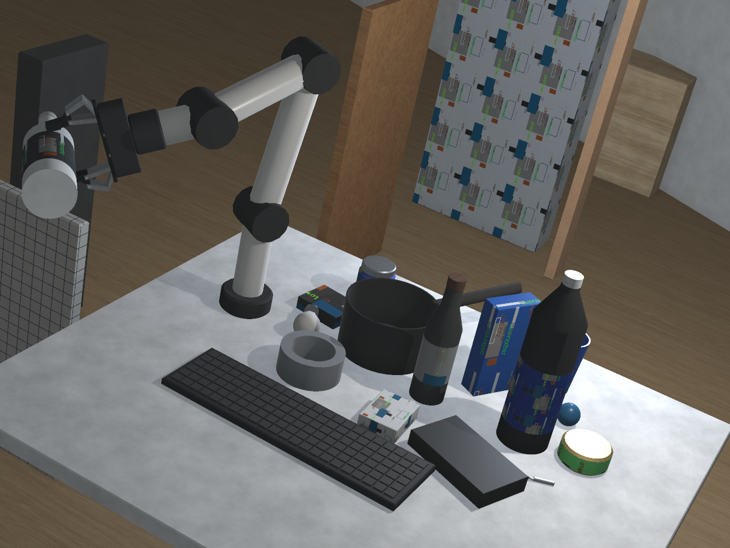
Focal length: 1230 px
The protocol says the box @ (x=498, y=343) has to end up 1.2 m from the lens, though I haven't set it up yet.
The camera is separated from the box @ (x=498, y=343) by 2.06 m.
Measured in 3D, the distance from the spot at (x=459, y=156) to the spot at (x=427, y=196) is 0.22 m.
